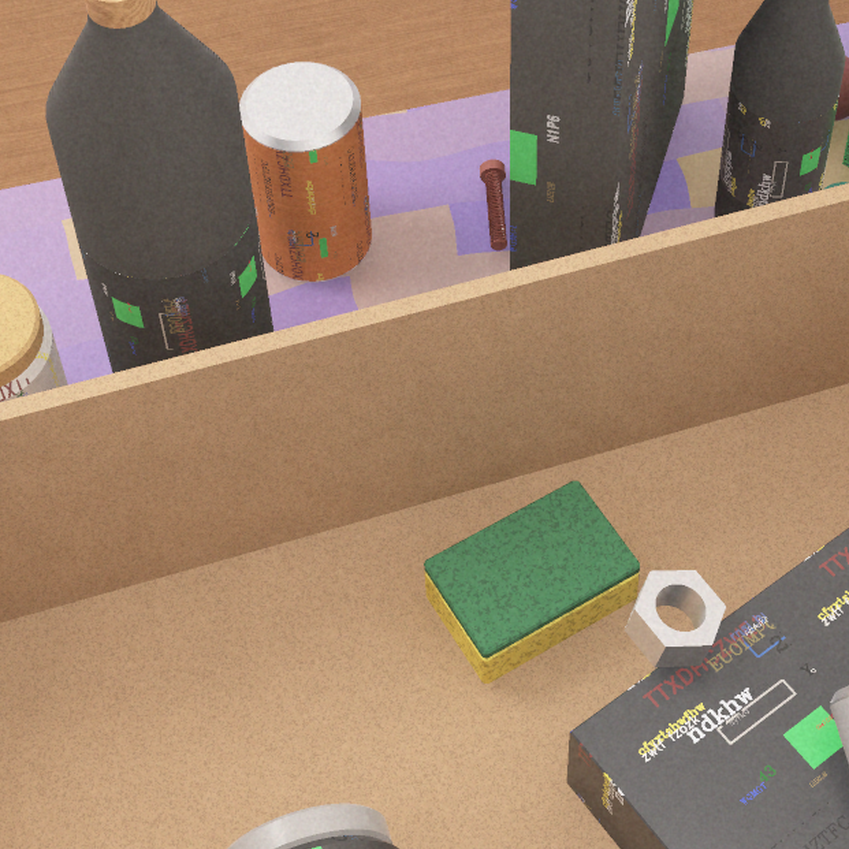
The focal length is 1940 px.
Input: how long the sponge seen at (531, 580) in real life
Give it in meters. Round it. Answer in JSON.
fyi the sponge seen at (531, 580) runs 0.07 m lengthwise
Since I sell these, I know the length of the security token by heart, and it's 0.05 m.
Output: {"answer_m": 0.07}
